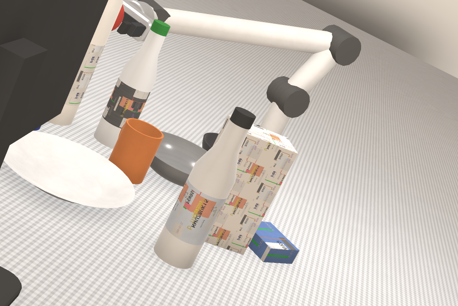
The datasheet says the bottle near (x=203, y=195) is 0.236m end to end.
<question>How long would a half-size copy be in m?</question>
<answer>0.118</answer>
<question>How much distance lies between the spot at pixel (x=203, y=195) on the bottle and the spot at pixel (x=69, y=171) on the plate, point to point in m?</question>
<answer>0.256</answer>
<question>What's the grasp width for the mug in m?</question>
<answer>0.064</answer>
